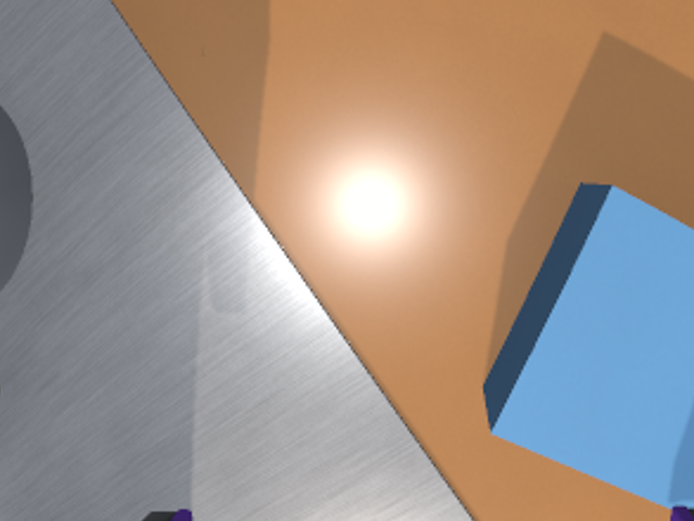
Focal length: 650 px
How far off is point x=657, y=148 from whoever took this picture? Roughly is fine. 11 cm
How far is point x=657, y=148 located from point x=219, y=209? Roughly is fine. 8 cm
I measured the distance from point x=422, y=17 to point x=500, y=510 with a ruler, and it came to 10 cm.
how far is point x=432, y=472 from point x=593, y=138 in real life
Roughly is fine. 7 cm
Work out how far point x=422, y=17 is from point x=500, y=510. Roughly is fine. 10 cm
